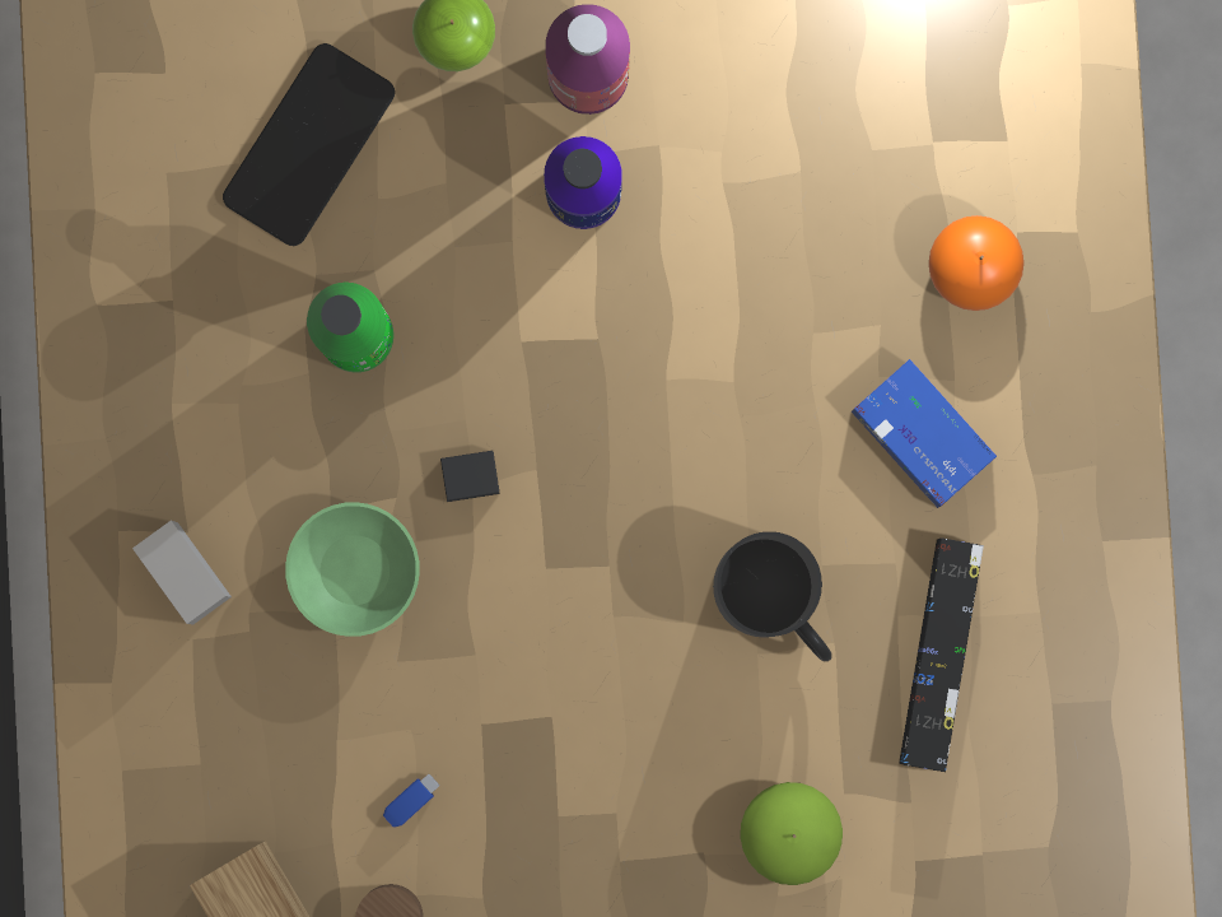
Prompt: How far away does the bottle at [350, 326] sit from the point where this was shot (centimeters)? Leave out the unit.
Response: 273

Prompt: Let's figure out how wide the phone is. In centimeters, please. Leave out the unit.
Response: 7

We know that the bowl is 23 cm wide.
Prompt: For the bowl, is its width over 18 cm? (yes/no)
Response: yes

